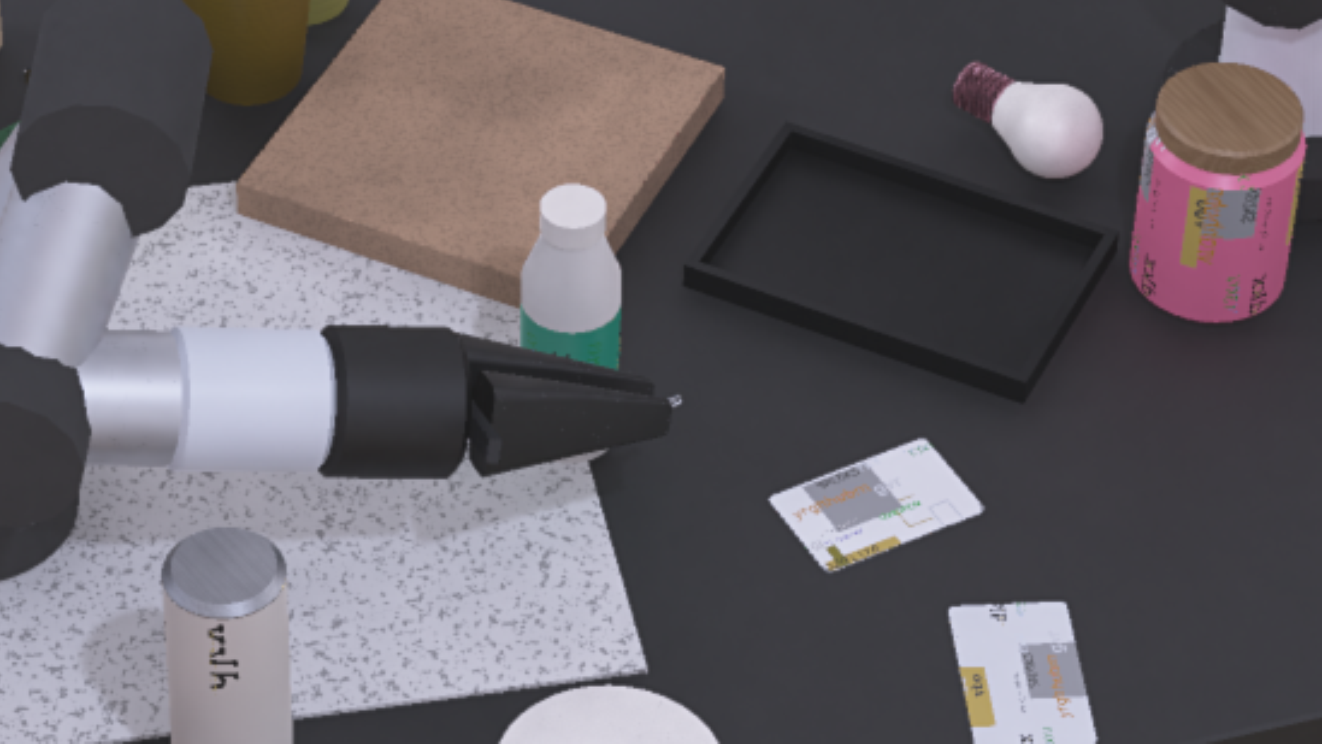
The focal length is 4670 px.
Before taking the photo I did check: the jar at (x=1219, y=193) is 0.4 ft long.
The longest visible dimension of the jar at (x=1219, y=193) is 0.4 ft.
